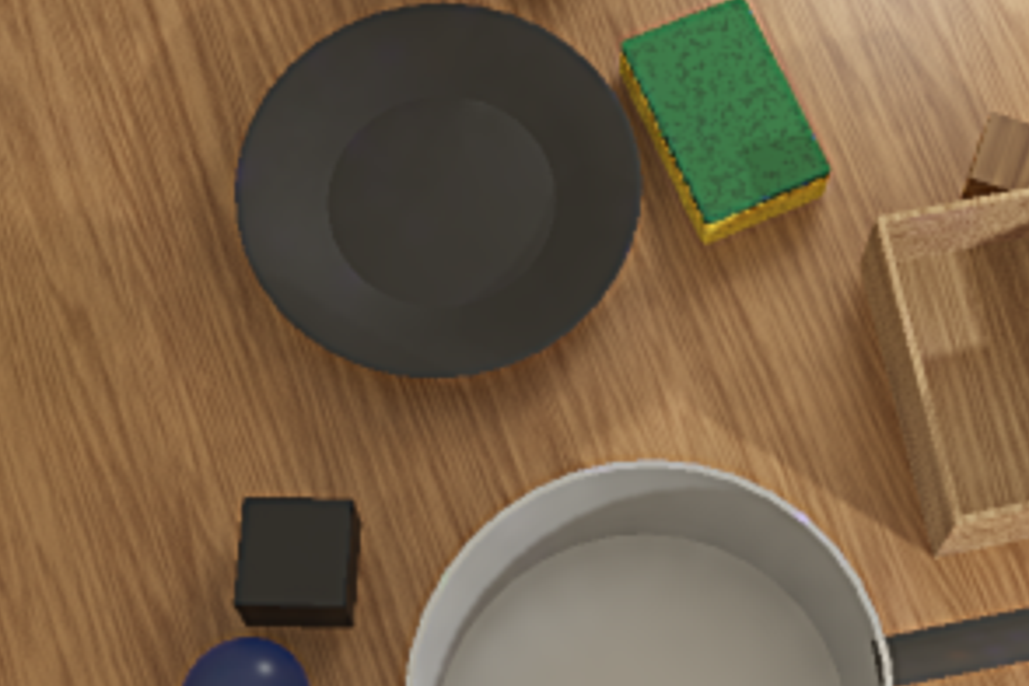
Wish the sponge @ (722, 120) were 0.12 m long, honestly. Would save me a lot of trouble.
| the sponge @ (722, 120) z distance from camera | 1.169 m |
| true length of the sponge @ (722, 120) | 0.108 m |
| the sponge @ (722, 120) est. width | 0.071 m |
